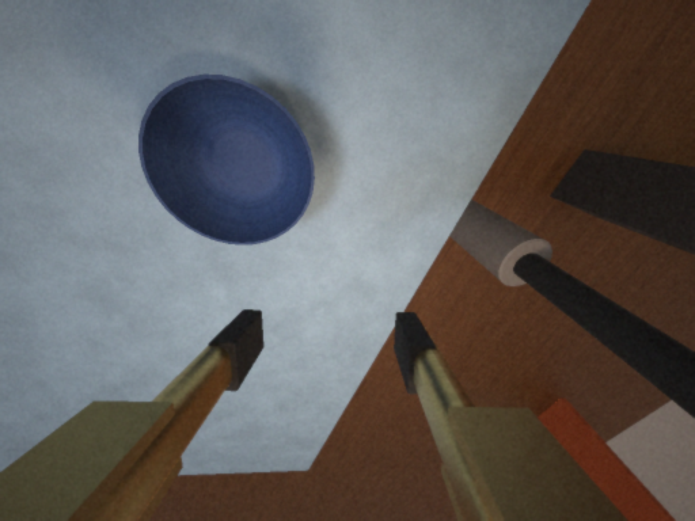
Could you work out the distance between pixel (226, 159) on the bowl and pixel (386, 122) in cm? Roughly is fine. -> 18 cm
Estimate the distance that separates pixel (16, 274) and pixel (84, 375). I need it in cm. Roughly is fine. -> 19 cm
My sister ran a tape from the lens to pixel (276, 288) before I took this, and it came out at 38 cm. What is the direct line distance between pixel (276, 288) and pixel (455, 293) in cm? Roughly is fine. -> 123 cm
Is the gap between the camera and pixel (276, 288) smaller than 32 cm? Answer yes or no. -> No
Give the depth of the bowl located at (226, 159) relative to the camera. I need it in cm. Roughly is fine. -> 28 cm
